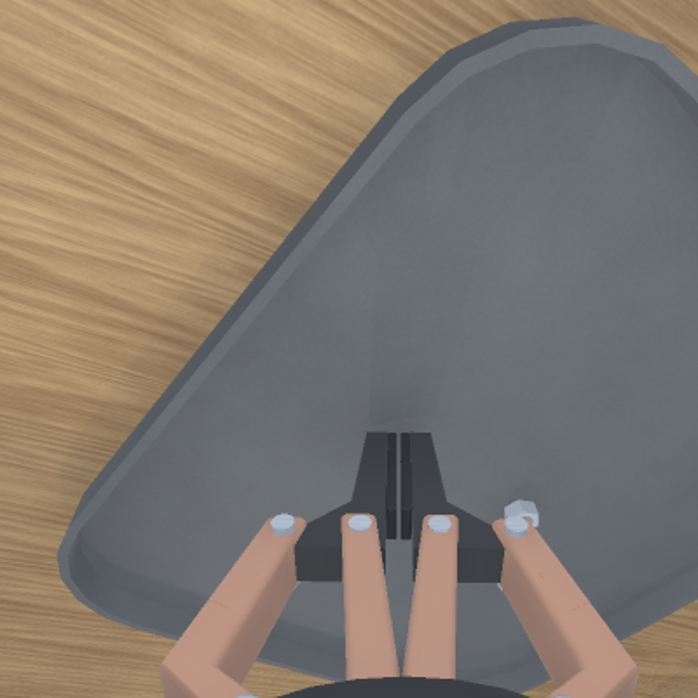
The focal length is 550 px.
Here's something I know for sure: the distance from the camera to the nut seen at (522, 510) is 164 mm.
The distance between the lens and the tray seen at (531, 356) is 136 mm.
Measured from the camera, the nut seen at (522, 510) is 164 mm away.
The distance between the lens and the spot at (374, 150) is 97 mm.
